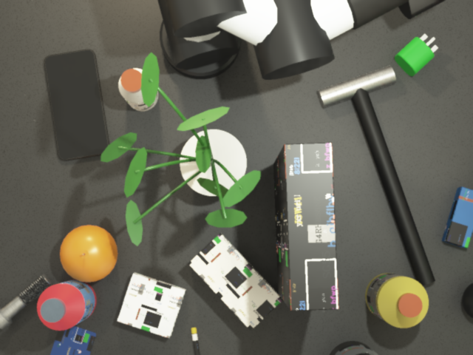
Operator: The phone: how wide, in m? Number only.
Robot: 0.07
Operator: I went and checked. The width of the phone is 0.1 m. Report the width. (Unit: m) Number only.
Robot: 0.1
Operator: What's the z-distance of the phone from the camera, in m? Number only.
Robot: 1.73
